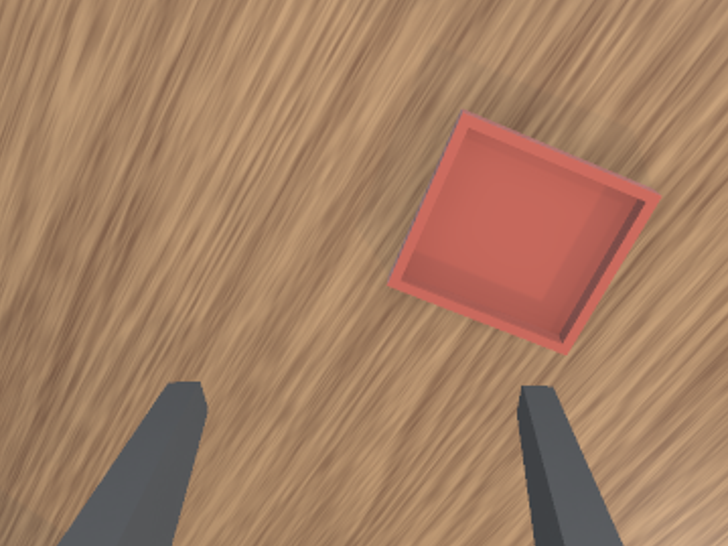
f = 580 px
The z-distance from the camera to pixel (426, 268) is 29 cm.
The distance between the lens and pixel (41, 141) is 29 cm.
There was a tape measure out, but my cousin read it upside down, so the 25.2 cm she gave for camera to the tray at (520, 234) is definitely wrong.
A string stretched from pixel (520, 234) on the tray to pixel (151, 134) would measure 18.4 cm.
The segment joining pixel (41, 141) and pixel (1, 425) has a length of 18.4 cm.
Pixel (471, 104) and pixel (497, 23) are 3.6 cm apart.
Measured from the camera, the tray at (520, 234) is 27.6 cm away.
